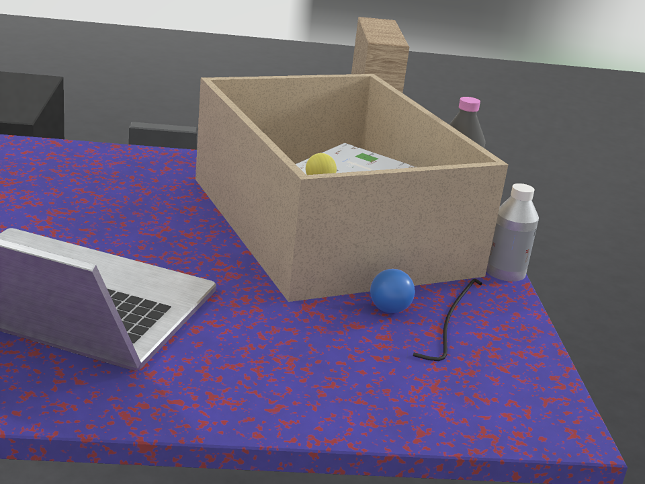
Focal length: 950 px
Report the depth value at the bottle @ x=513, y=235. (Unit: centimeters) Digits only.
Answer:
129.8
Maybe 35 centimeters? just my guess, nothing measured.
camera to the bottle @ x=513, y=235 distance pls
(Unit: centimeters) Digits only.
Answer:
129.8
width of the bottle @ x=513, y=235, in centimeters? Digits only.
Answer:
5.4
